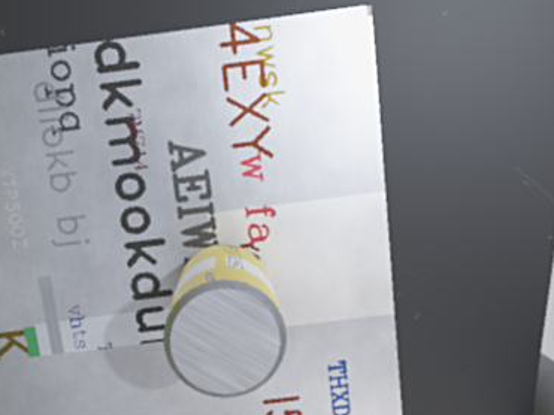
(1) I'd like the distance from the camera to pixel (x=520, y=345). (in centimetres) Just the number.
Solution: 45.2
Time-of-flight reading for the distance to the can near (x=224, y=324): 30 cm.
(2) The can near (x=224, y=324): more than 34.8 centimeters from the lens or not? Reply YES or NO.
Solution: NO
